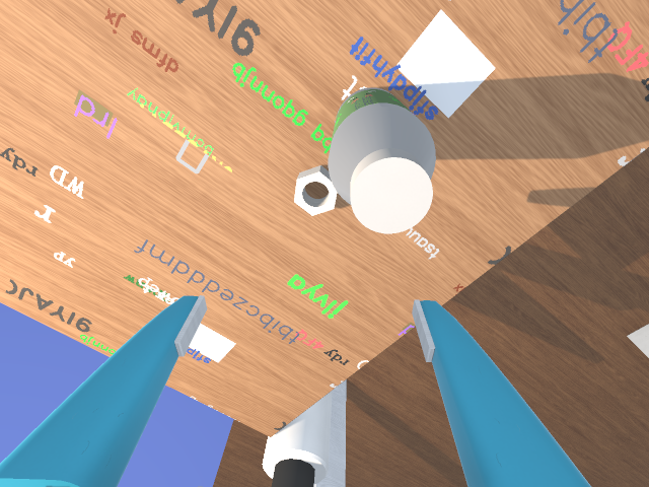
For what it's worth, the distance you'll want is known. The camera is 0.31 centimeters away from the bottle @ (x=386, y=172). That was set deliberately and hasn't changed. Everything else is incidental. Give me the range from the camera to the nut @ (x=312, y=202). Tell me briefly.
Estimated at 27.2 centimeters.
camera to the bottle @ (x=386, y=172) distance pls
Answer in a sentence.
I think there's been a mix-up: it looks like 11.9 centimeters, not 0.31 centimeters.
